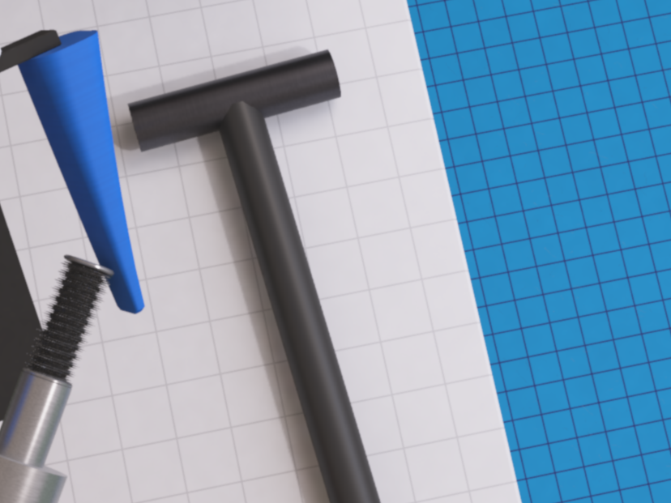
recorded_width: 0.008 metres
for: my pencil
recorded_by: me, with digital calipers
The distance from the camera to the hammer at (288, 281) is 0.896 metres.
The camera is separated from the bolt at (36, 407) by 0.62 metres.
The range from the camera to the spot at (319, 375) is 0.886 metres.
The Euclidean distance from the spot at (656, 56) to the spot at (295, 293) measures 1.064 metres.
